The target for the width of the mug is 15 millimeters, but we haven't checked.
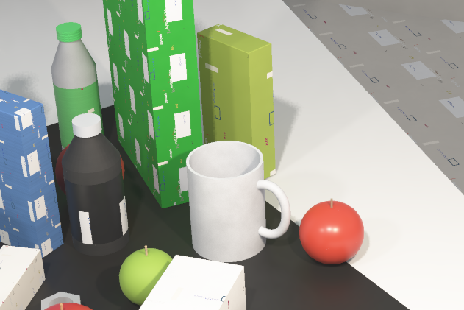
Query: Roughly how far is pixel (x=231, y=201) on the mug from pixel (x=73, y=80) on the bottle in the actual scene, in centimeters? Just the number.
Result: 29.9
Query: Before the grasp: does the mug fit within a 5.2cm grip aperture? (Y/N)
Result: N.
